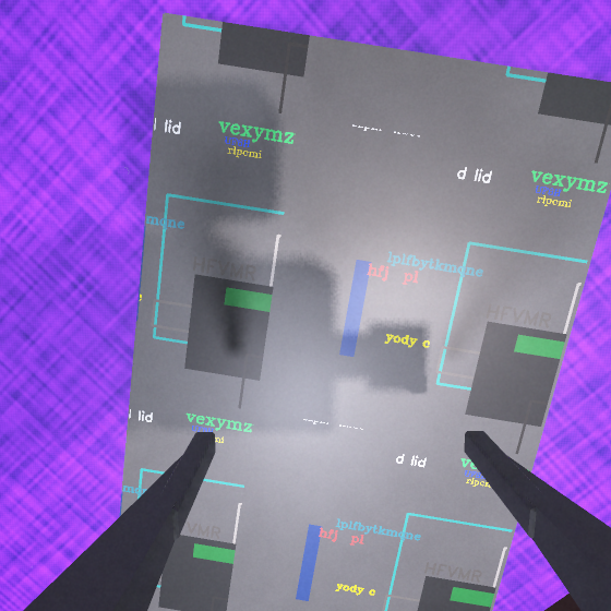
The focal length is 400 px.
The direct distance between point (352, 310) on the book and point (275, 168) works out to 0.061 metres.
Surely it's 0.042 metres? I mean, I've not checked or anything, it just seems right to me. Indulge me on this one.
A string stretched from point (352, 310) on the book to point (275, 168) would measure 0.061 metres.
